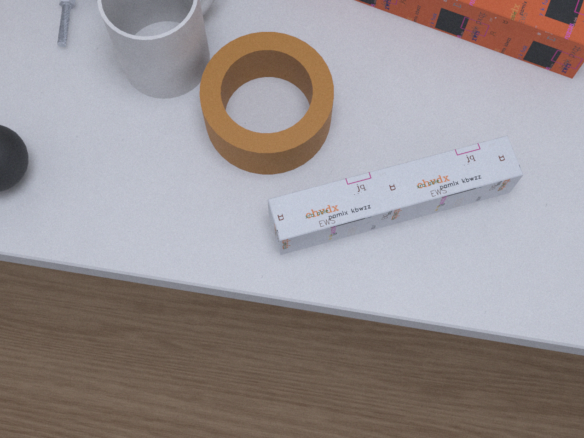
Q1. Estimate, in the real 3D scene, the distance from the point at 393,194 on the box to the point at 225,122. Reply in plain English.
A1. Close to 14.8 cm.

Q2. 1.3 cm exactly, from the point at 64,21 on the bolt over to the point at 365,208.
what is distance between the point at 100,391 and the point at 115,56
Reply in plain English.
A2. approx 76.4 cm

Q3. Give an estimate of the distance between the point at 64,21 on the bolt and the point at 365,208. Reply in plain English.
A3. I think there's been a mix-up: it looks like 32.6 cm, not 1.3 cm.

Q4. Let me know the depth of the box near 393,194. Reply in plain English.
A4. Close to 64.2 cm.

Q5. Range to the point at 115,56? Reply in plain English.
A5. The point at 115,56 sits about 72.8 cm away.

